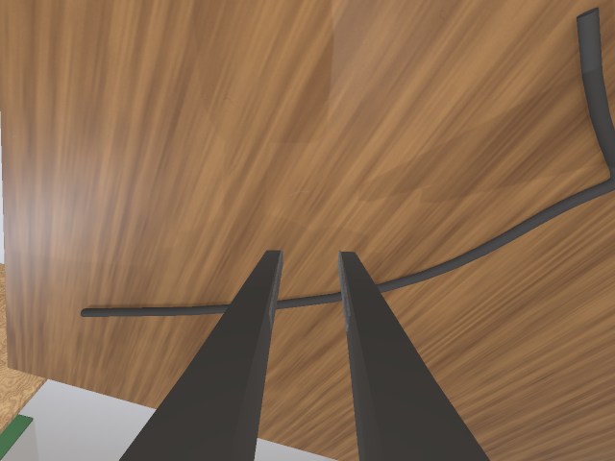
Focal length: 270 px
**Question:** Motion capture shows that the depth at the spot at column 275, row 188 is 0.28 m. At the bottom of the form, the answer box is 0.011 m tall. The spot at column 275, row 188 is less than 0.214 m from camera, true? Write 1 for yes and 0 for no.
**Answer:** 0

